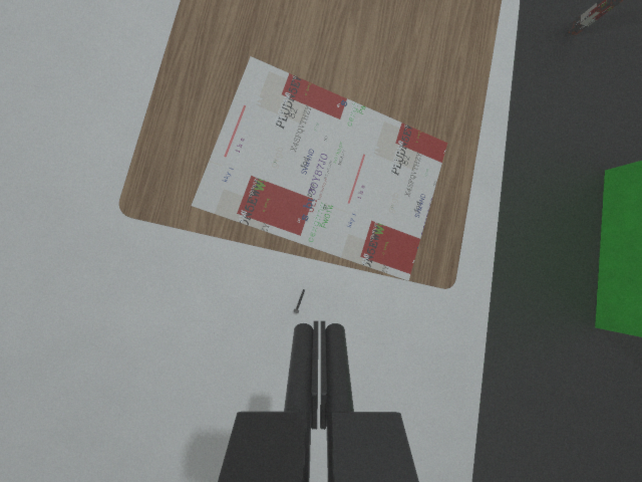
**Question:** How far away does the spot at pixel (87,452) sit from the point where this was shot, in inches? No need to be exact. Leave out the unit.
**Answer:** 12

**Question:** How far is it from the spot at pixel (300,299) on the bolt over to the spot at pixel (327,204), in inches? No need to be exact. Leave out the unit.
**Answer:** 5

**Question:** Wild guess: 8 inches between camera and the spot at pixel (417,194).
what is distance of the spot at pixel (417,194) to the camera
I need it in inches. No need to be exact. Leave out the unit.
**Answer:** 15

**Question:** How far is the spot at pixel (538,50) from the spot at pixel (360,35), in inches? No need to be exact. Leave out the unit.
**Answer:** 56

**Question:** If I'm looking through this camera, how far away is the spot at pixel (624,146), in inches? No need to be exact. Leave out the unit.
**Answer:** 53

